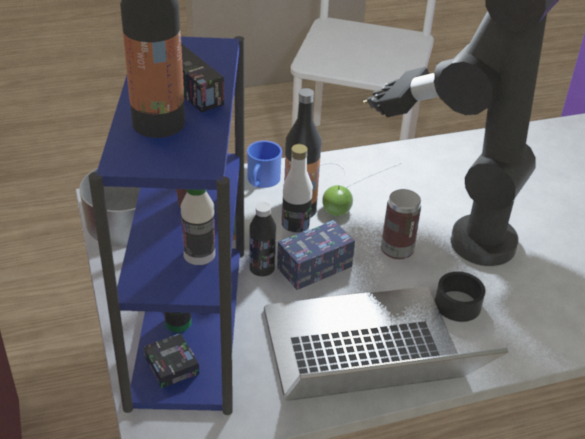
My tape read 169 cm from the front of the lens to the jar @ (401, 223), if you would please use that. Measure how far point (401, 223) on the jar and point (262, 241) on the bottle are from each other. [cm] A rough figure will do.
28 cm
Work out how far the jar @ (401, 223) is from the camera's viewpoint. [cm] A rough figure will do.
169 cm
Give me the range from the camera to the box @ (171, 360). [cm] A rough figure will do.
147 cm
